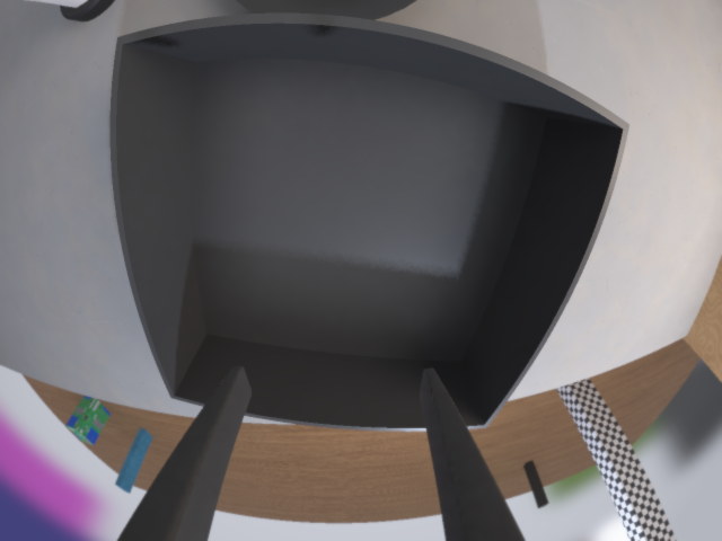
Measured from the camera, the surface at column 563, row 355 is 304 mm away.
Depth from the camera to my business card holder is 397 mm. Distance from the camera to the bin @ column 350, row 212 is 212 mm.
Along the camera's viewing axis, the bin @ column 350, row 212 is 212 mm out.
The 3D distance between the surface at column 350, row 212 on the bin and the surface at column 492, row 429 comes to 2267 mm.
